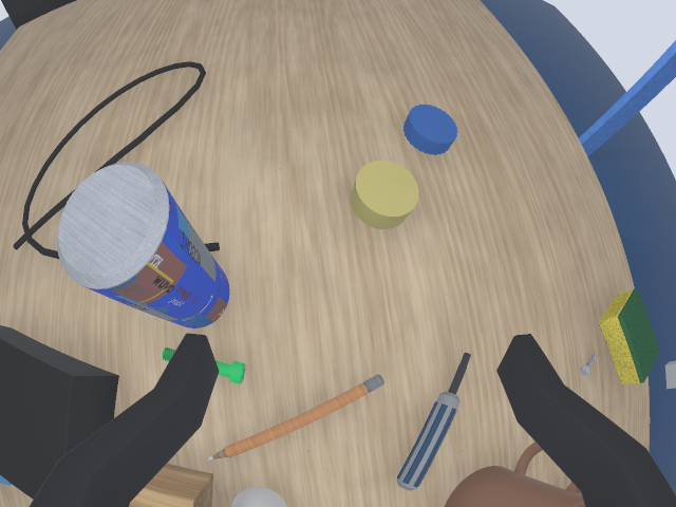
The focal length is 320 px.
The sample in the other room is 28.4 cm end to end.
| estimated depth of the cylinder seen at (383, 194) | 24 cm |
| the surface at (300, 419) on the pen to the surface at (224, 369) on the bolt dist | 6.2 cm |
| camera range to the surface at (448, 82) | 34 cm |
